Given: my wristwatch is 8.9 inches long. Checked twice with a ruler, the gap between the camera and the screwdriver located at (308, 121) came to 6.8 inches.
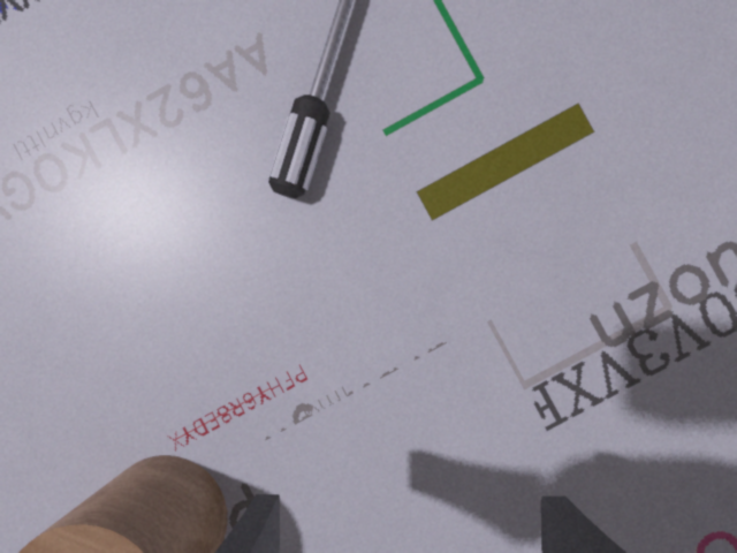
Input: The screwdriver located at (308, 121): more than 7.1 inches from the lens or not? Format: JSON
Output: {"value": false}
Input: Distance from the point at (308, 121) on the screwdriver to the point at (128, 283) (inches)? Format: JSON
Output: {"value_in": 3.8}
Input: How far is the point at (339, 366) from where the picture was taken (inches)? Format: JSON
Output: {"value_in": 7.4}
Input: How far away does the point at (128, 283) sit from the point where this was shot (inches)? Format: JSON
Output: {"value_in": 7.5}
